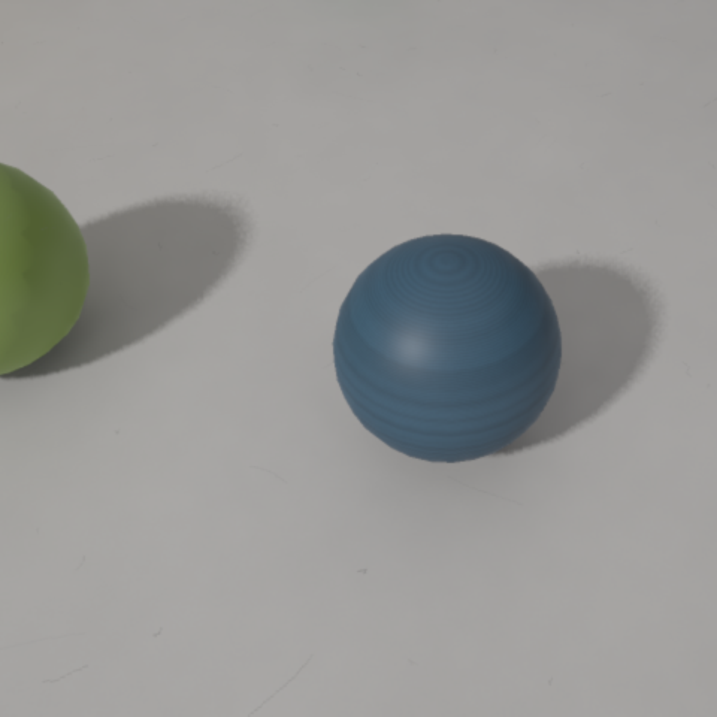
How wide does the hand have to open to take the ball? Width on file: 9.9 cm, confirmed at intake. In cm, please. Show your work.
Real size = 9.9 cm (as stated)
Answer: 9.9 cm
